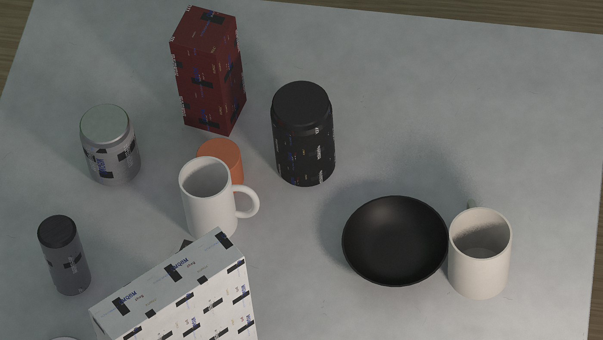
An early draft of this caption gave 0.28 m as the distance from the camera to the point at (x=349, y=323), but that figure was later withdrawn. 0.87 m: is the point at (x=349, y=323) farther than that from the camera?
Yes.
